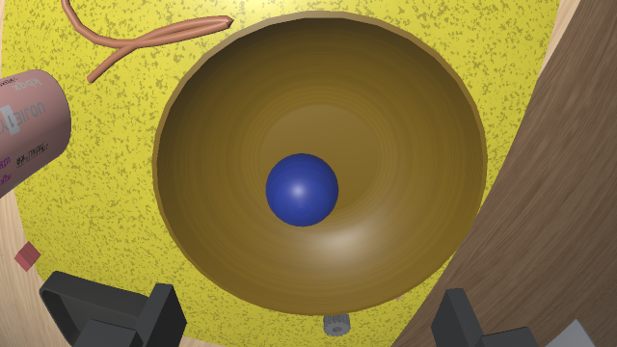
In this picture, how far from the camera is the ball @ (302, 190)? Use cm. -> 16.3 cm.
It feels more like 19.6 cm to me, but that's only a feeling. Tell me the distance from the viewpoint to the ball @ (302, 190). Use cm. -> 16.3 cm.
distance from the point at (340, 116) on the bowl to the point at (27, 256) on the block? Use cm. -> 34 cm.
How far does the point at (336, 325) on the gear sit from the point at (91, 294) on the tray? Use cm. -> 24 cm.
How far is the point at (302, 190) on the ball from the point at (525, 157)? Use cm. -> 115.5 cm.
